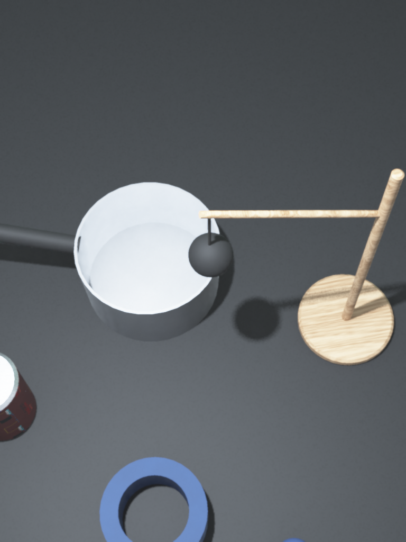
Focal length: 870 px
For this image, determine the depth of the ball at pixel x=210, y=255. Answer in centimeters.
about 80cm
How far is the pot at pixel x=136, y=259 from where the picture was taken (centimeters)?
about 110cm
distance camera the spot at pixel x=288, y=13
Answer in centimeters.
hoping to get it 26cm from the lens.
about 127cm
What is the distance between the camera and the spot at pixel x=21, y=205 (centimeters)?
about 114cm
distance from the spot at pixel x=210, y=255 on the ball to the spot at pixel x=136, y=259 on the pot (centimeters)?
about 31cm
